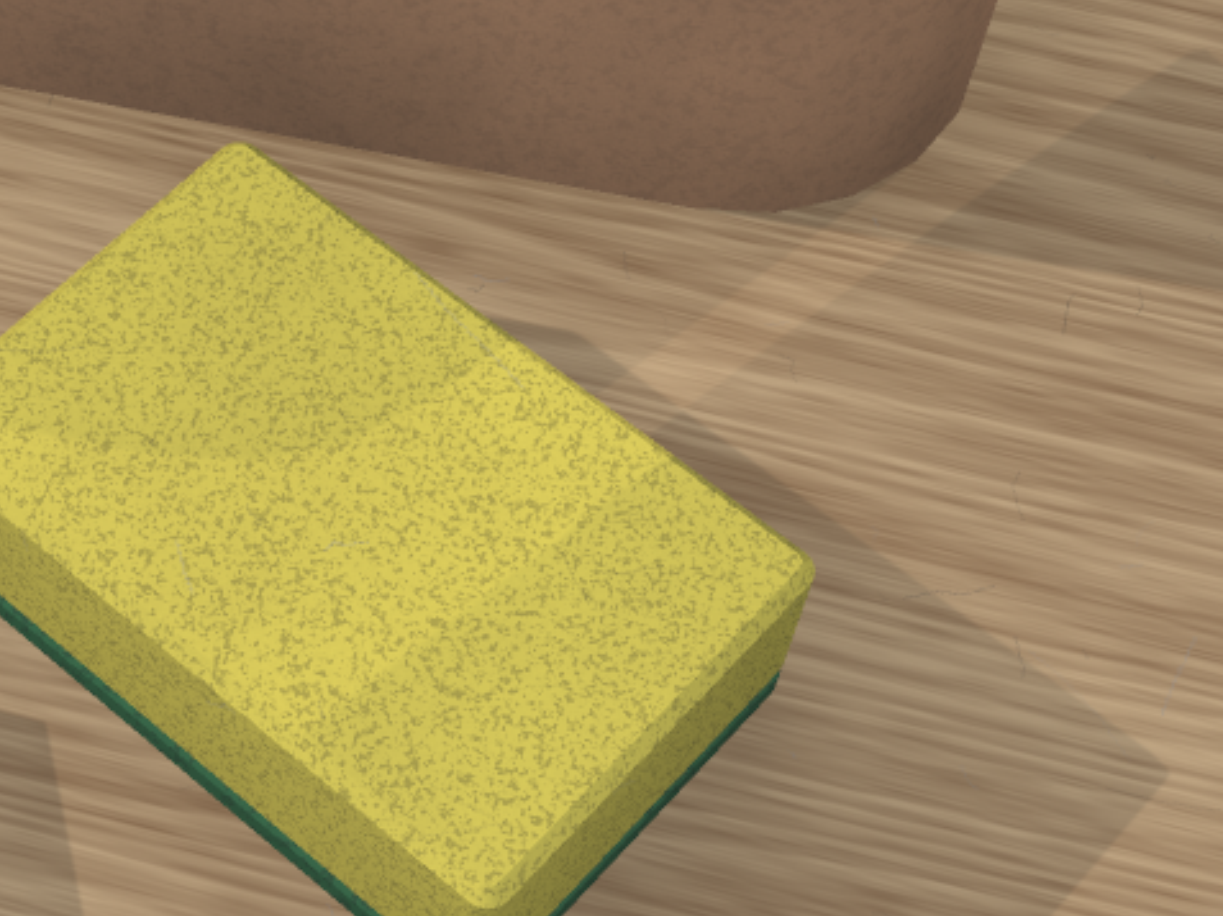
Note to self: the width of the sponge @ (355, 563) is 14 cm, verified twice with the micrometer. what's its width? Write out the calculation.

Real span = 14.0 cm (your figure)
Answer: 14.0 cm
